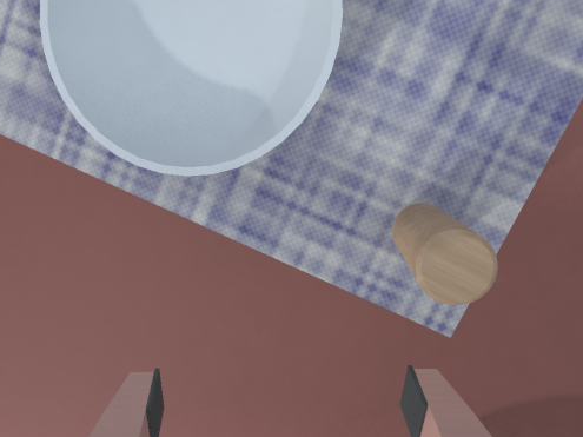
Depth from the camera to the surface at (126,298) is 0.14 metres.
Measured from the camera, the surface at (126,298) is 0.14 metres away.
